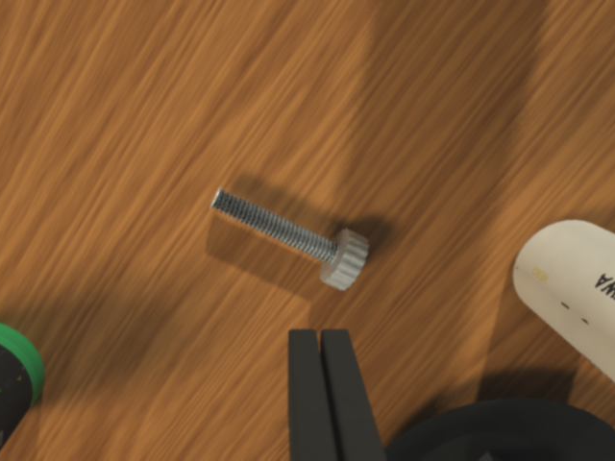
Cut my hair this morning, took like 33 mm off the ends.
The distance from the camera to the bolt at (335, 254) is 233 mm.
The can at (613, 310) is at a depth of 192 mm.
